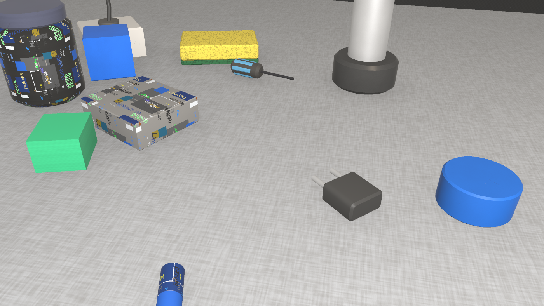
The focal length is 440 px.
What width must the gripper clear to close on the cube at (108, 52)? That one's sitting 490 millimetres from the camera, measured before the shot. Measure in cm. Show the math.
Distance from the camera ≈ 49.0 cm (given)
Opposite edges: (85, 55), (131, 48)
Size in the image = √((131 - 85)² + (55 - 48)²) = 47 px
Actual size = distance from the camera × size in the image / focal length = 49.0 × 47 / 440 = 5.2 cm
